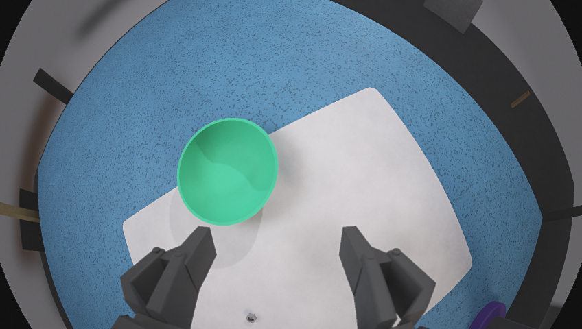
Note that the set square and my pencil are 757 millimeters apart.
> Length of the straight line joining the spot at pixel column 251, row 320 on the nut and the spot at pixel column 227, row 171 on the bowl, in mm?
roughly 163mm
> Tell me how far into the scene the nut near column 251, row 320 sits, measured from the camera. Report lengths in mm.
I'd estimate 149mm.
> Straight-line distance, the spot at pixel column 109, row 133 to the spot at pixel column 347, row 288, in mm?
Just about 438mm.
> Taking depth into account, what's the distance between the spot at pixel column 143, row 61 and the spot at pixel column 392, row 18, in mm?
2393mm
